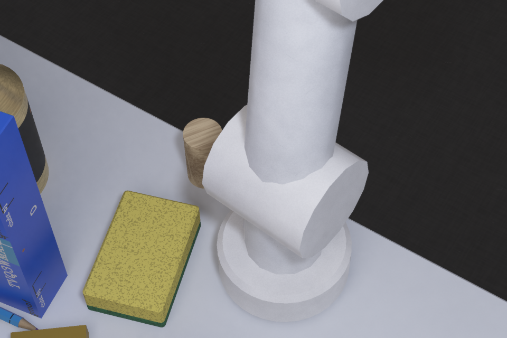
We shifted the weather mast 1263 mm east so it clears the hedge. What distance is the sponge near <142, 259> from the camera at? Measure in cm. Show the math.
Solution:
Actual size ≈ 8.9 cm
Endpoints: (120, 317), (163, 198)
Size in the image = √((163 − 120)² + (317 − 198)²) = 127 px
Focal length ≈ 1000 px
Depth = focal length × actual size / size in the image = 1000 × 8.9 / 127 = 70.1 cm
